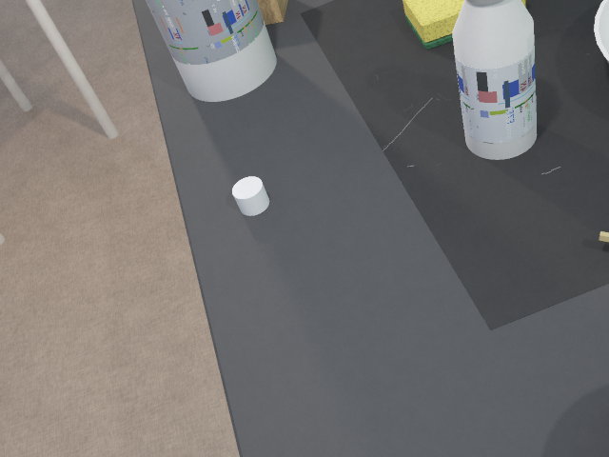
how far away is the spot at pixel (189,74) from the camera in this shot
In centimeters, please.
60.1
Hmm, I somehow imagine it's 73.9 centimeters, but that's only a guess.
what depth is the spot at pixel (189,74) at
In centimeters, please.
60.1
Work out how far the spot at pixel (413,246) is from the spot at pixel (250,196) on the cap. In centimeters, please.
12.2
